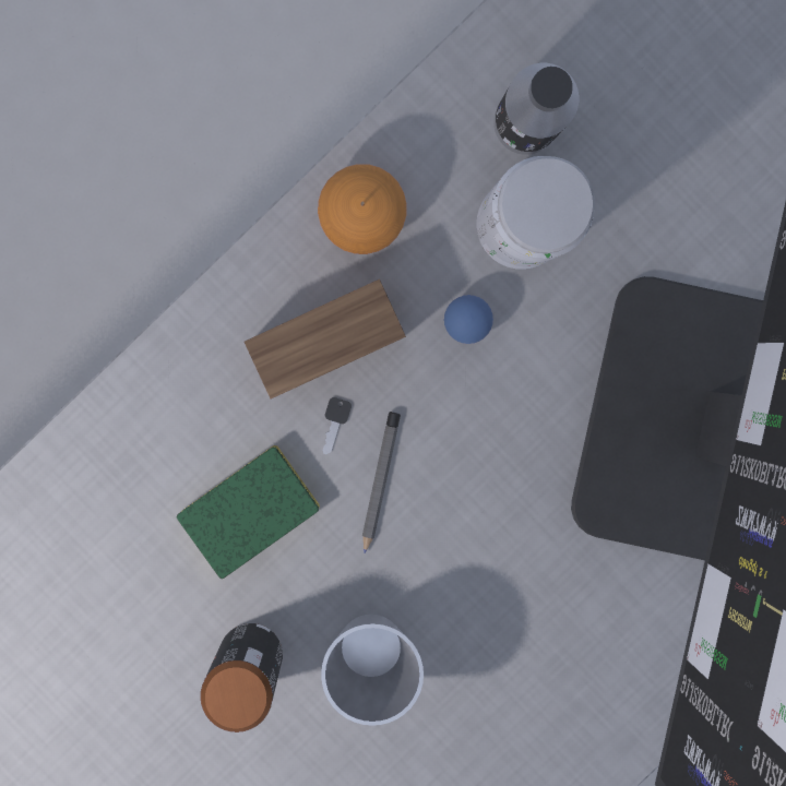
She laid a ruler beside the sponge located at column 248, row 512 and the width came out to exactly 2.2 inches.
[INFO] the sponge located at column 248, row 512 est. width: 2.2 inches
